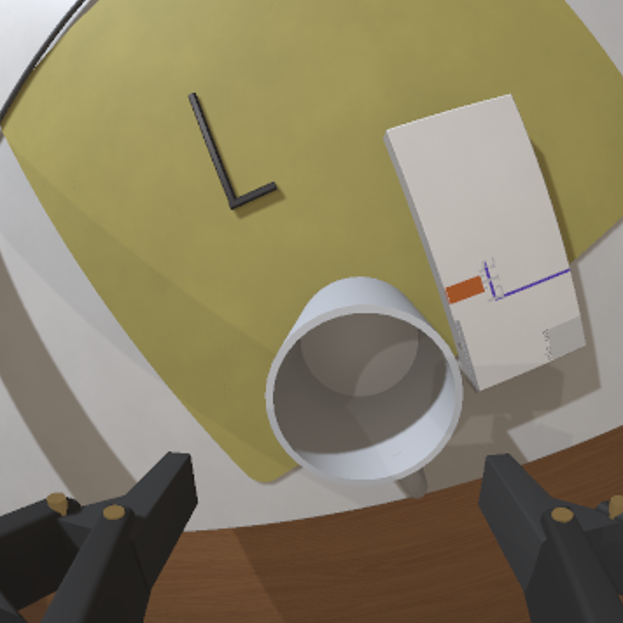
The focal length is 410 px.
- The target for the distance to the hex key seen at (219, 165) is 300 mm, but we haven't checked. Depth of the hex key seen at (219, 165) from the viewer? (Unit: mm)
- 232 mm
